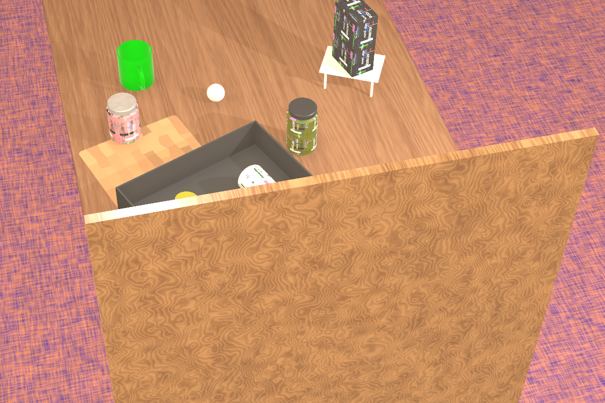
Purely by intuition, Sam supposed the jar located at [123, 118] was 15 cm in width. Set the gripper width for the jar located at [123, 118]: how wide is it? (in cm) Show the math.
Distance ≈ 269.5 cm
Endpoints: (108, 120), (138, 116)
Size in the image = sqrt((138 - 108)^2 + (120 - 116)^2) = 30 px
Focal length ≈ 1150 px
Physical size = distance * size in the image / focal length = 269.5 * 30 / 1150 = 7.0 cm
